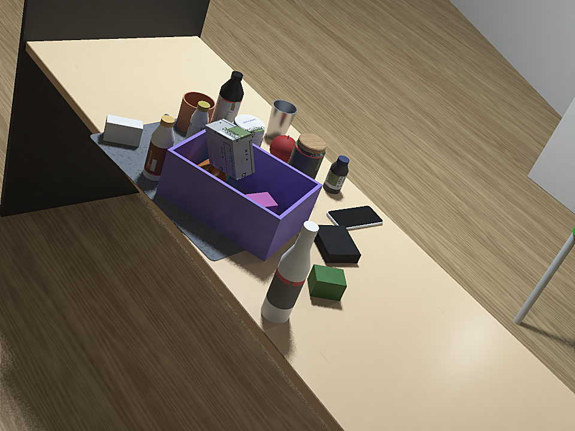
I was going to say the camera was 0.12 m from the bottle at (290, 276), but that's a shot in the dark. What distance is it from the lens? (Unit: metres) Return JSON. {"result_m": 1.48}
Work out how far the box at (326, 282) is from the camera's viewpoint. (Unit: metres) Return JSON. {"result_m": 1.62}
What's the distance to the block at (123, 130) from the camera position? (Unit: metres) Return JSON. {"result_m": 1.85}
